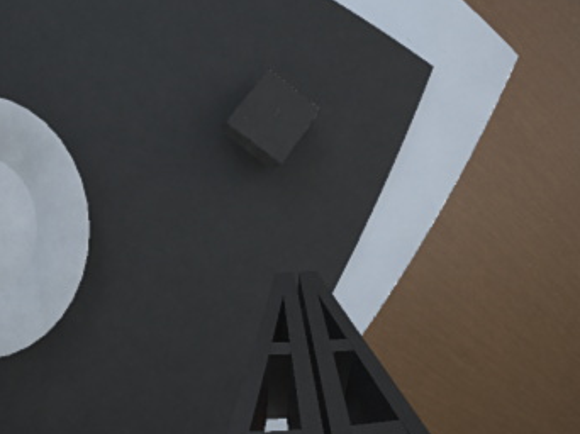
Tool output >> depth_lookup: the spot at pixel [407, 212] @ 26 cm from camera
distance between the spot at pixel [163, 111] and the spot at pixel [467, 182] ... 91.3 cm
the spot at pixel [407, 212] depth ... 26 cm
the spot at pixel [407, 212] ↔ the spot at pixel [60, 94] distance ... 20.6 cm
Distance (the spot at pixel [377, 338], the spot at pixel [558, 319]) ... 57.3 cm
